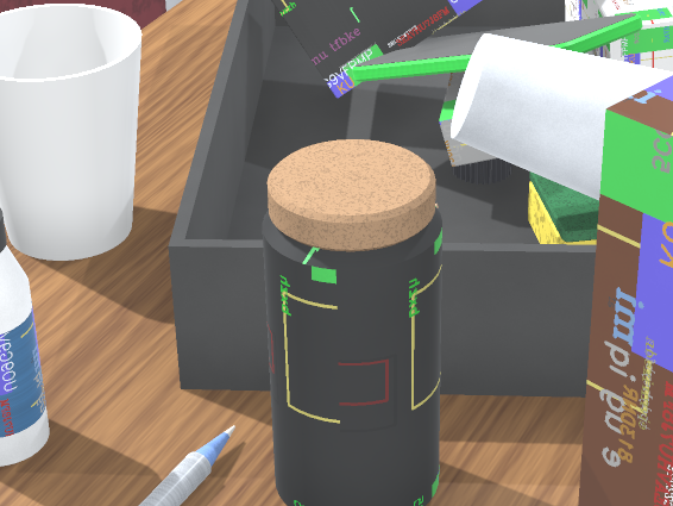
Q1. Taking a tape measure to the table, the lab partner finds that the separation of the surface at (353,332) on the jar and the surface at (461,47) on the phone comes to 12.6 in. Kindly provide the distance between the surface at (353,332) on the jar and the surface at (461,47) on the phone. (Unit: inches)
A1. 12.6

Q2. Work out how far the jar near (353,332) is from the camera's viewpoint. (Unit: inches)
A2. 26.6

